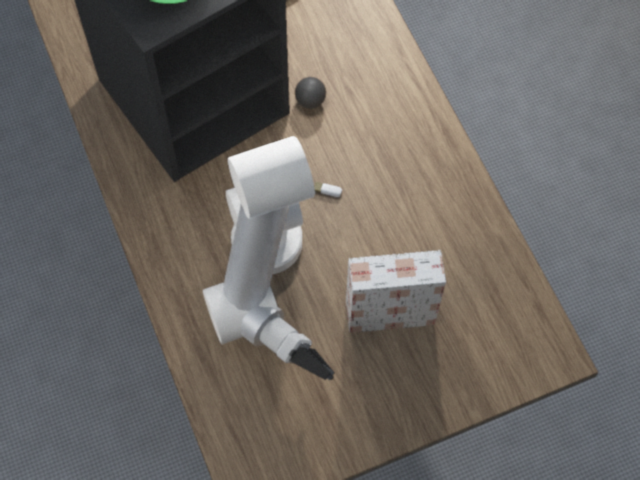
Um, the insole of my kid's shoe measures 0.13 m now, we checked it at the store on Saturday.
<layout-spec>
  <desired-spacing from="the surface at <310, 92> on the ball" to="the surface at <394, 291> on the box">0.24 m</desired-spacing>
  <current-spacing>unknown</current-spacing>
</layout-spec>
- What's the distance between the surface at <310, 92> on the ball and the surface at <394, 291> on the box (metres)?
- Around 0.53 m.
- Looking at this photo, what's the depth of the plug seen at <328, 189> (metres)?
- Around 2.3 m.
